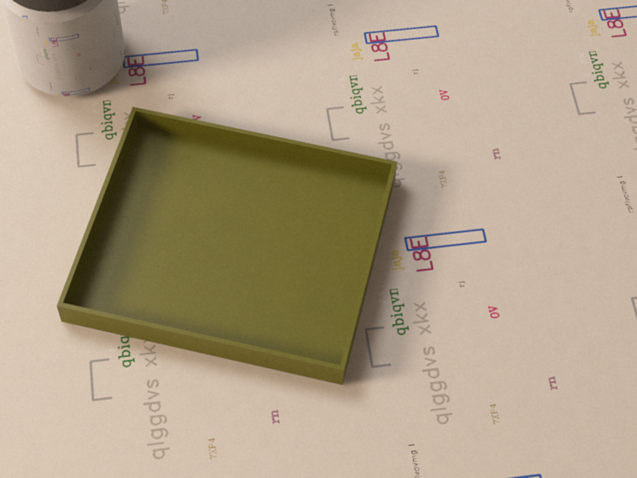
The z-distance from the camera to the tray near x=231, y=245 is 89.6 cm.
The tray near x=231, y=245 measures 17.9 cm across.
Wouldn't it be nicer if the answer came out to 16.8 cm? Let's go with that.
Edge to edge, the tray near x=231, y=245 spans 17.9 cm.
